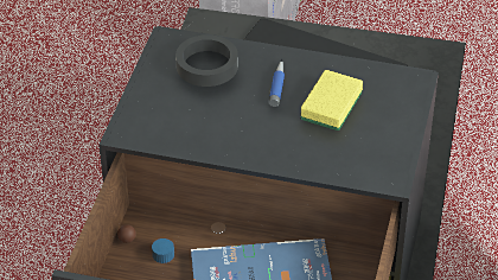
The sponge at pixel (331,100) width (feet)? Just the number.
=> 0.2
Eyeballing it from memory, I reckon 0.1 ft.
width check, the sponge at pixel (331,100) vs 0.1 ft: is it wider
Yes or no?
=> yes
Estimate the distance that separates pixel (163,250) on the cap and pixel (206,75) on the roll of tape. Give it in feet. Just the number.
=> 0.9
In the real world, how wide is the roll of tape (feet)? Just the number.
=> 0.3
